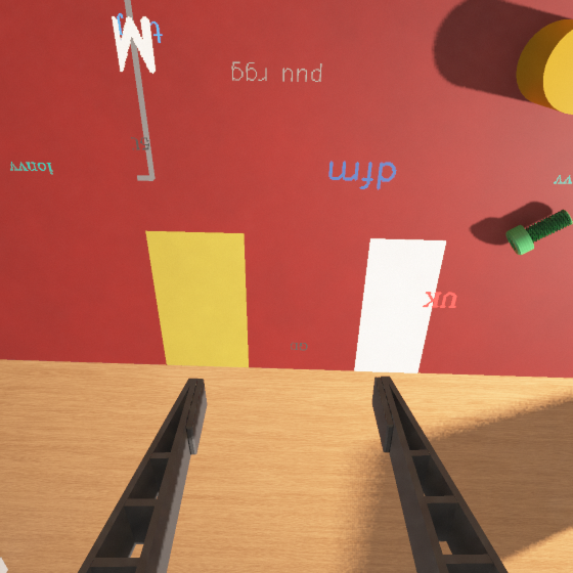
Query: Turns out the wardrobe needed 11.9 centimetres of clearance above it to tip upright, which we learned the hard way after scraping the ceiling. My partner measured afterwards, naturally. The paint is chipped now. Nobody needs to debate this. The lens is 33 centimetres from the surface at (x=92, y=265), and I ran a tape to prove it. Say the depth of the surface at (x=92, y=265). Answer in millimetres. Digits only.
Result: 330
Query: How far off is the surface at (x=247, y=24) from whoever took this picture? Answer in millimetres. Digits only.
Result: 248
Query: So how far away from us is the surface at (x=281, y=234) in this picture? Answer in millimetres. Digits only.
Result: 313
